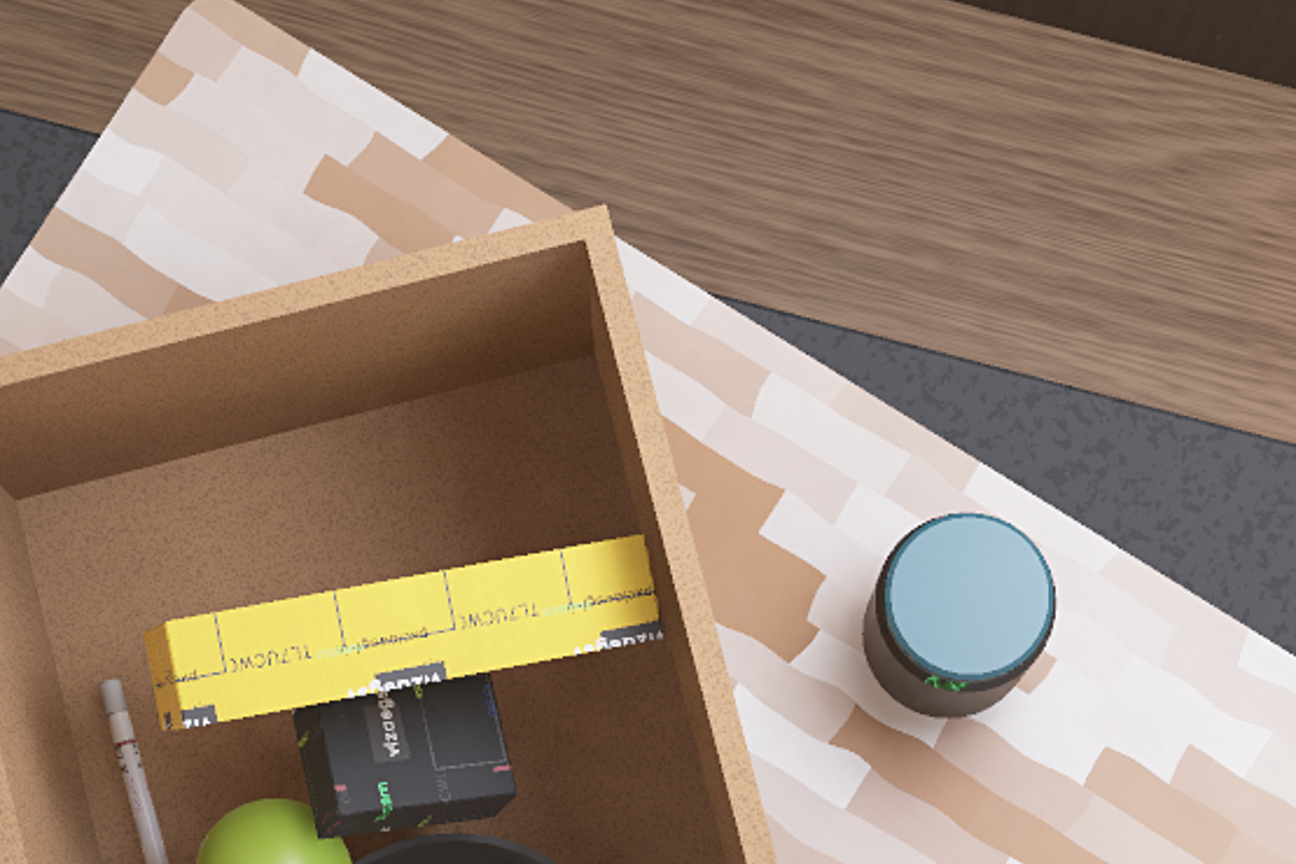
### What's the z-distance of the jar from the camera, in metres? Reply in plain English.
The jar sits 1.52 m from the camera.

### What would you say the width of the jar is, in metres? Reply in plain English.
The jar has a width of 0.07 m.

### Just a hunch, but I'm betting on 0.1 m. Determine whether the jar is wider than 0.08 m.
Nope

